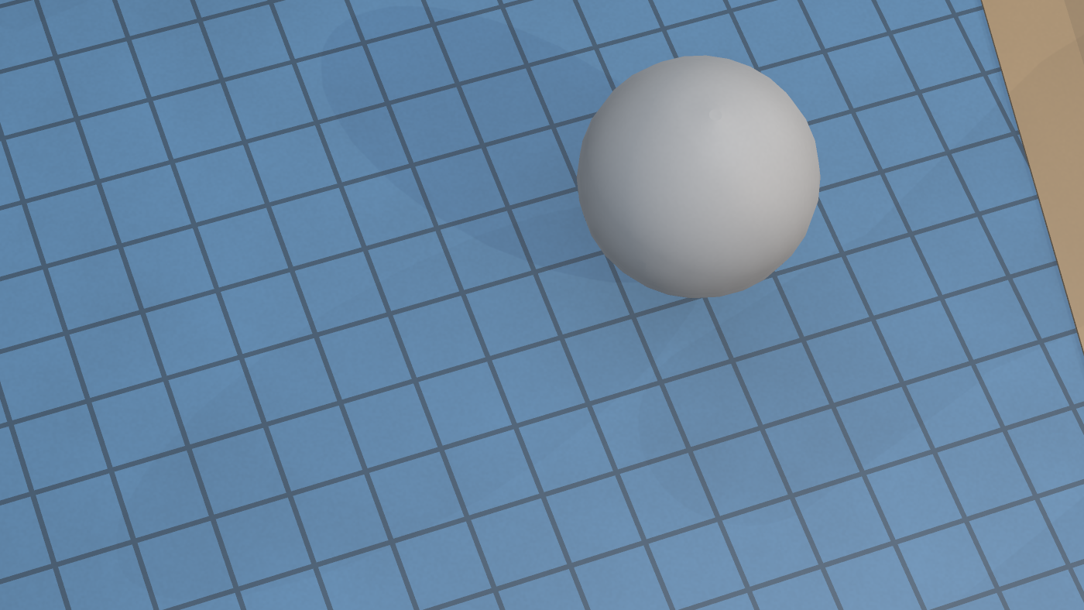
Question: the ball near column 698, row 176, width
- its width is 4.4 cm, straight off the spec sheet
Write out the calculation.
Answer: Real size = 4.4 cm (your figure)
Answer: 4.4 cm
